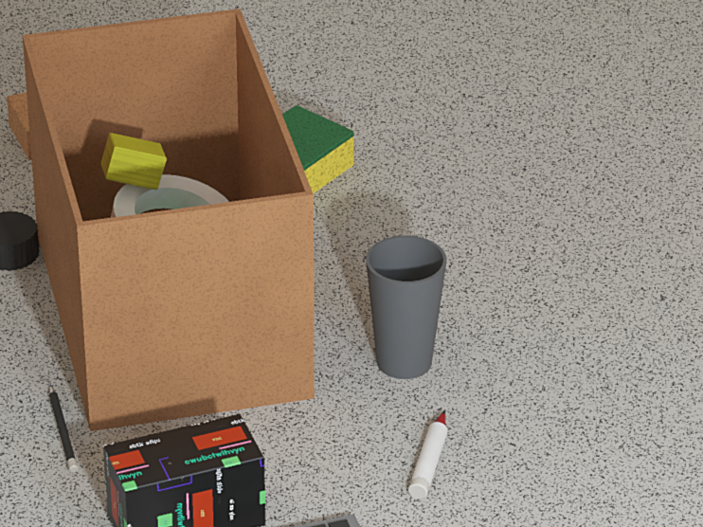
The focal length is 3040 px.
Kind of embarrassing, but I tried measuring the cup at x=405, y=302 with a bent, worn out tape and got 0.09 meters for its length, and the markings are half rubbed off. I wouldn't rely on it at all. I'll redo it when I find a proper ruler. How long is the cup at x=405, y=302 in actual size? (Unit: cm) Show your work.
Distance ≈ 269.3 cm
Endpoints: (389, 375), (409, 235)
Span in the image = √((409 - 389)² + (375 - 235)²) = 141 px
Physical span = distance · span in the image / focal length = 269.3 · 141 / 3040 = 12.5 cm
